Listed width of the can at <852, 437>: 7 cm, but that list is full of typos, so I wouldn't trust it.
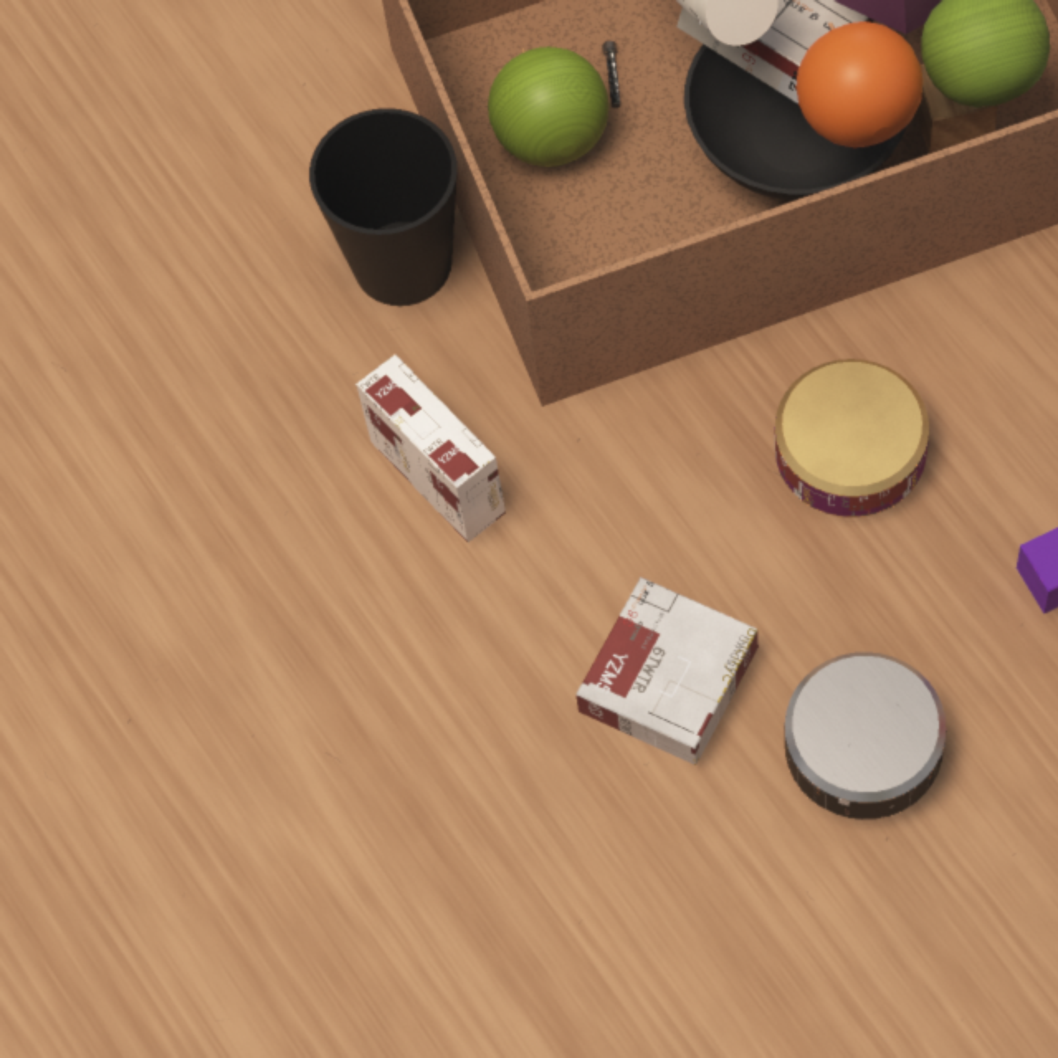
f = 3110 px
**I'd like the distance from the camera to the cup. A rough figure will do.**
177 cm.

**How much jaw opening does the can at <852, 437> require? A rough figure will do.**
8 cm.

